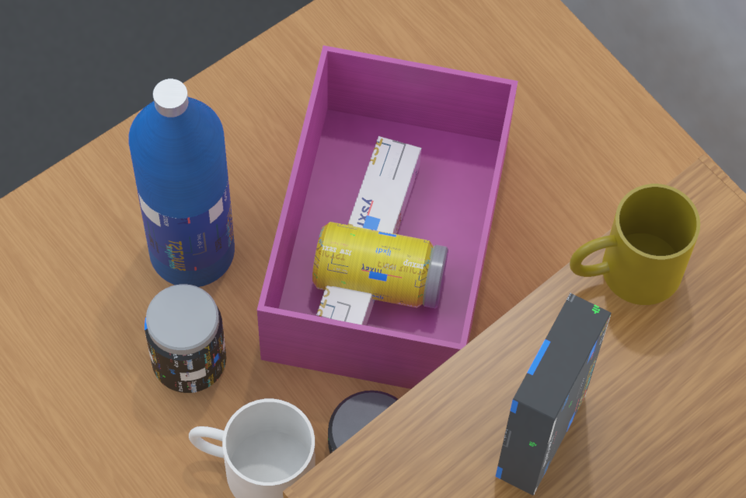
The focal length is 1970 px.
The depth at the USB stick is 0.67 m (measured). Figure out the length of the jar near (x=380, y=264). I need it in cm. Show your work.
Depth ≈ 194.5 cm
Opposite edges: (316, 253), (442, 277)
Size in the image = √((442 − 316)² + (277 − 253)²) = 128 px
Physical size = depth × size in the image ÷ focal length = 194.5 × 128 ÷ 1970 = 12.6 cm
